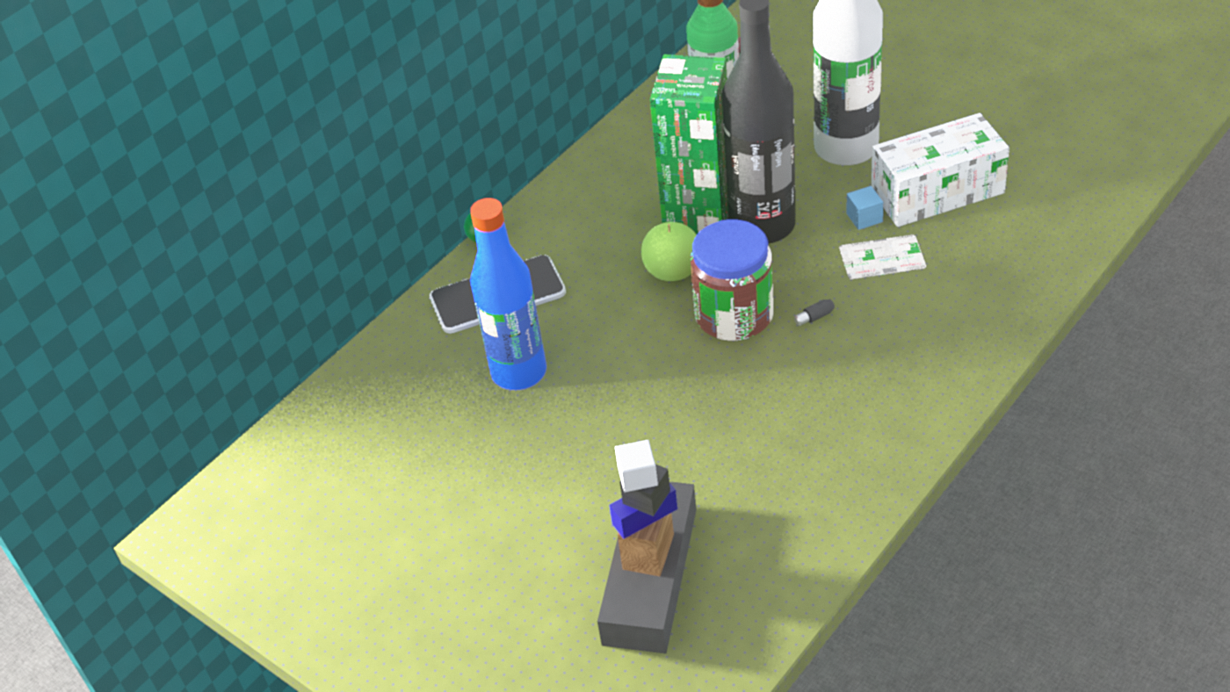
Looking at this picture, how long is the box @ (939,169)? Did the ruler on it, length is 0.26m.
Along its longest axis, the box @ (939,169) measures 0.26m.
